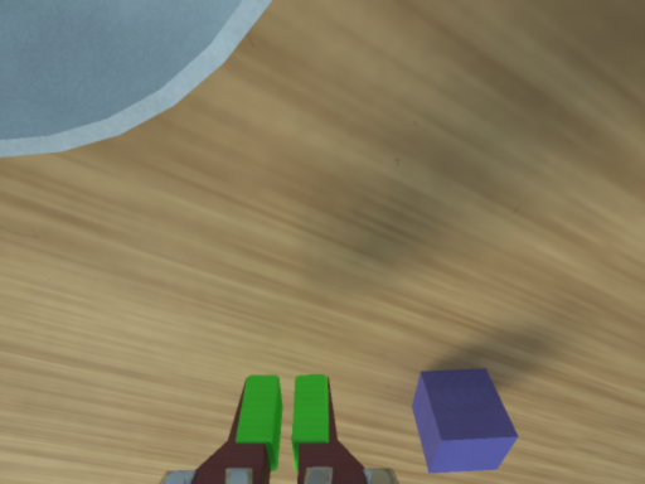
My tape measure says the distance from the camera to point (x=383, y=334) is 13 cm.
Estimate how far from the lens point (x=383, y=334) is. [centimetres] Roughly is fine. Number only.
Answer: 13
